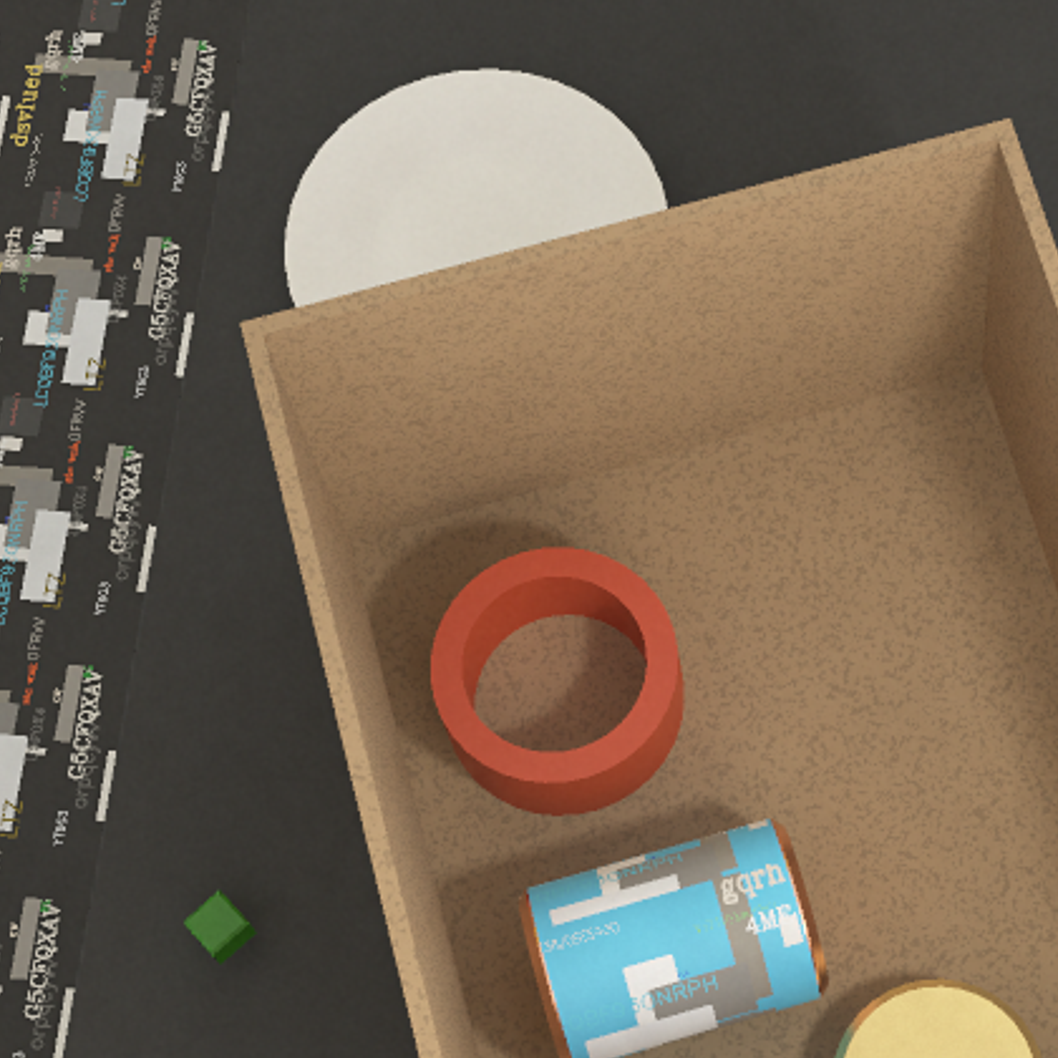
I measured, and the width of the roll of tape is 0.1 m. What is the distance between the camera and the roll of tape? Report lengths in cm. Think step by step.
True size = 10.0 cm (as stated)
Edge pixels: (447, 726), (674, 635)
Apparent size = sqrt((674 - 447)**2 + (726 - 635)**2) = 245 px
Focal length ~ 3290 px
Distance from the camera = focal length * true size / apparent size = 3290 * 10.0 / 245 = 134.3 cm
